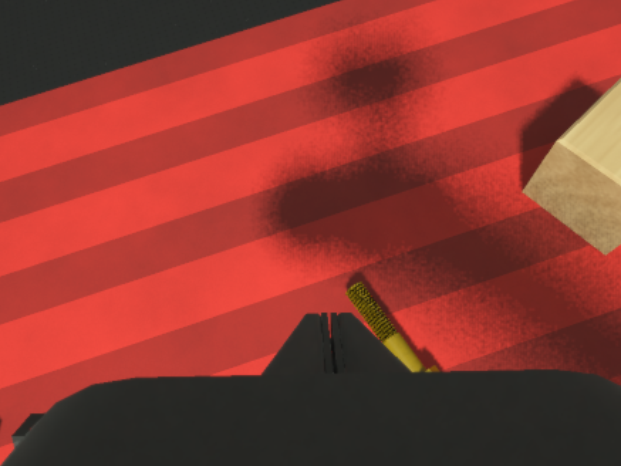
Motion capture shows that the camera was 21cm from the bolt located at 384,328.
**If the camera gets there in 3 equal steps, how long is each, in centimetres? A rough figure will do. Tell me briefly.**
Going by the figure you gave, it's 7cm.

